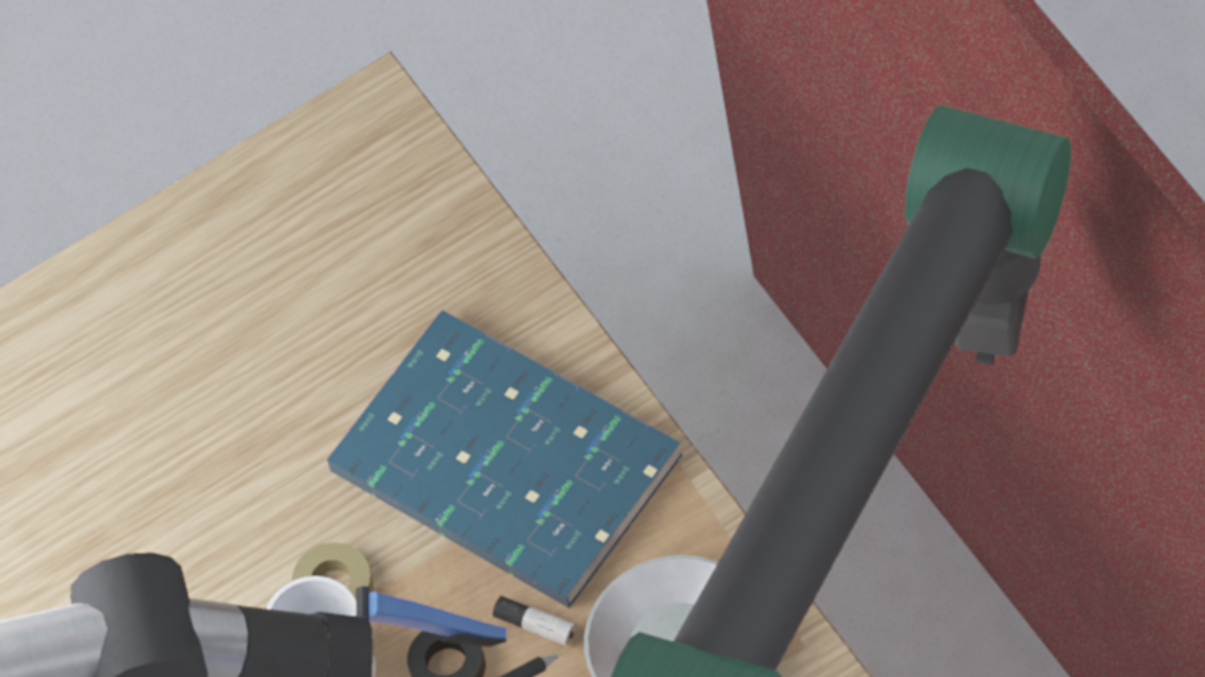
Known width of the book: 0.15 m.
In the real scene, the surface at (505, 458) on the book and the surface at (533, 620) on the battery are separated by 0.13 m, point to point.
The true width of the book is 0.15 m.
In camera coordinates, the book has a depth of 3.98 m.
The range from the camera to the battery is 3.92 m.
